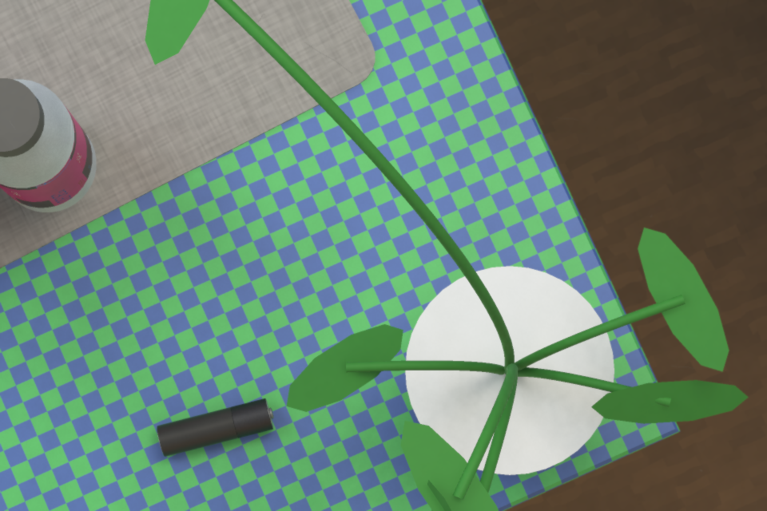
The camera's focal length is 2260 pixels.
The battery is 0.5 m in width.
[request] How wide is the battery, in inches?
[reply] 0.5 m can't be right. It looks like about 0.5 inches.
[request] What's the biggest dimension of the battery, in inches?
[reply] Around 2 inches, longest side.
